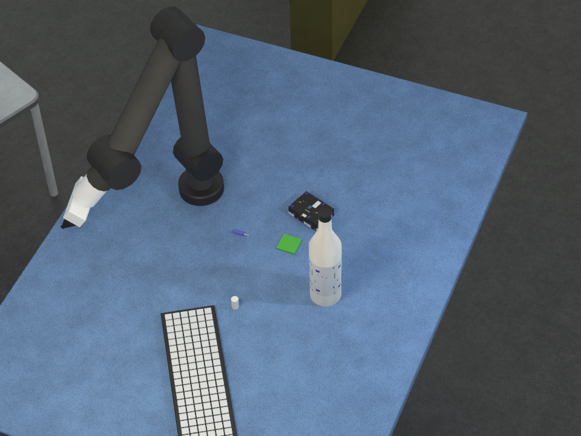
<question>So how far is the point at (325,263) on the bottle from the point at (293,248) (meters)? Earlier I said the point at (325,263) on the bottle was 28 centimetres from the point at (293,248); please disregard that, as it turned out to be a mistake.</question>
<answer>They're about 0.25 meters apart.</answer>
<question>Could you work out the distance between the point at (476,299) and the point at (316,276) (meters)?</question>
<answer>1.28 meters or so.</answer>
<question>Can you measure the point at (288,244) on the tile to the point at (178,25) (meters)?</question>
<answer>It's about 0.65 meters.</answer>
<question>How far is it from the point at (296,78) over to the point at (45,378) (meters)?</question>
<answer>Roughly 1.14 meters.</answer>
